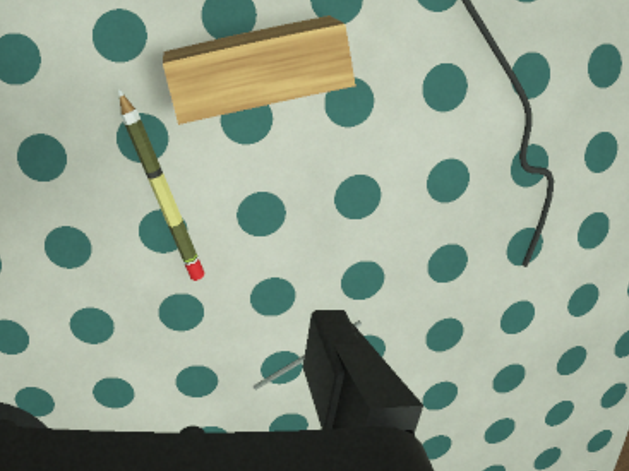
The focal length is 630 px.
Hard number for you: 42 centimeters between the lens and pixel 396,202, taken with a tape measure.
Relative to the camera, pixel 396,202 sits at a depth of 42 centimeters.
